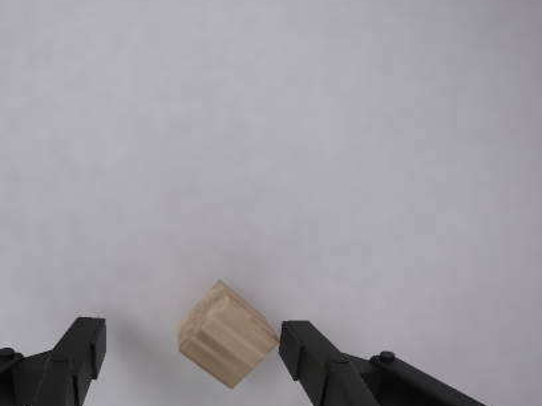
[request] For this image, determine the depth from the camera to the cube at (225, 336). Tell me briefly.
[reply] Looks like 12.9 cm.
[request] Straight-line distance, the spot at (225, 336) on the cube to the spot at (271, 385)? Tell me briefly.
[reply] ~4.9 cm
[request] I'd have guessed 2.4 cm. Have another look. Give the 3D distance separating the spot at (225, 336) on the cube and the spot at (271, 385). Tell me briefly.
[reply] About 4.9 cm, straight-line.
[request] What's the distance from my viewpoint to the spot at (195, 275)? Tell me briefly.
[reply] About 14.9 cm from the camera.
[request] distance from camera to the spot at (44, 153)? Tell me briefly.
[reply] It's roughly 13 cm from the lens.
